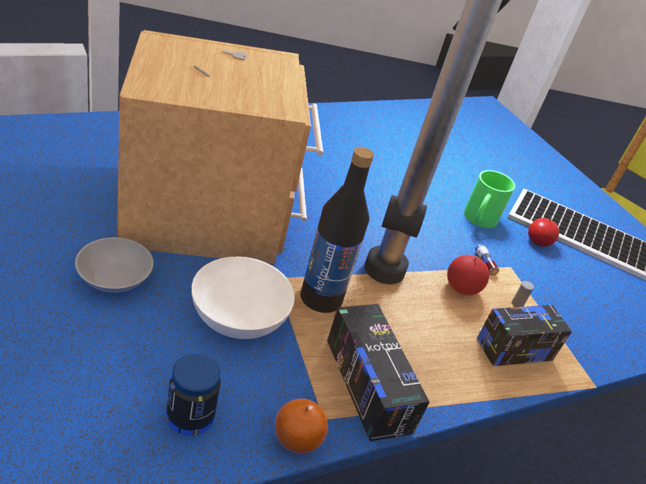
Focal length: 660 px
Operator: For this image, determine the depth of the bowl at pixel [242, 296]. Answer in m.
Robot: approx. 1.115 metres
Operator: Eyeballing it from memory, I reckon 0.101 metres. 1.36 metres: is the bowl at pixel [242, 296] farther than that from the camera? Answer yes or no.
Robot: no
